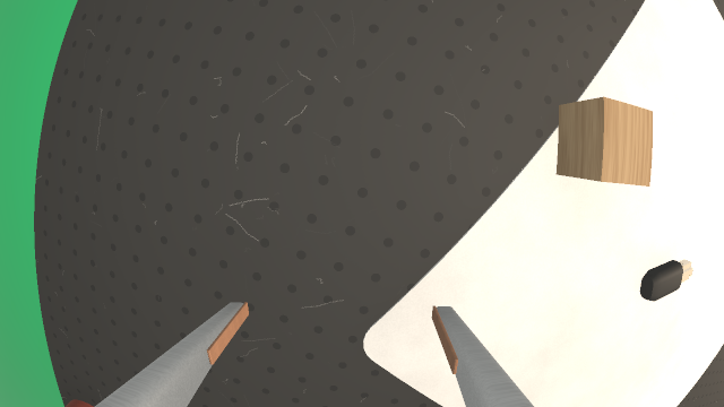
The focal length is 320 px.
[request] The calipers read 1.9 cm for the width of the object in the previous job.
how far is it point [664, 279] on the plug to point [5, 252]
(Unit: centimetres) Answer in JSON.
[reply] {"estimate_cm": 192}
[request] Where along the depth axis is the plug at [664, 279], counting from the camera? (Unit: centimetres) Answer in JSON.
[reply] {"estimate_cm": 11.9}
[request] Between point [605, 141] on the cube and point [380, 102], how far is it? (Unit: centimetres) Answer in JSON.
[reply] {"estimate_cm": 8.6}
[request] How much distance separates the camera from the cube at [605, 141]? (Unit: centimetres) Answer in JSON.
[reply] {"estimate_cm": 9}
